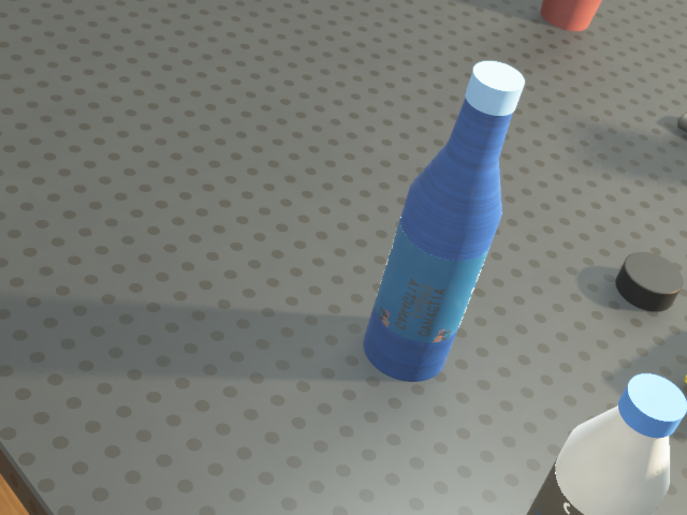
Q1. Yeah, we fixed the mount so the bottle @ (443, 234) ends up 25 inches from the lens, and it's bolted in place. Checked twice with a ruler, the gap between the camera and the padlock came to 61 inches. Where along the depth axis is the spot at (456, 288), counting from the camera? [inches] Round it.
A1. roughly 26 inches

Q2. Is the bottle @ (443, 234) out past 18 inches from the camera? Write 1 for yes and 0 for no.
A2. 1

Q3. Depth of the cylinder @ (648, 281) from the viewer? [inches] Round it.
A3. roughly 32 inches

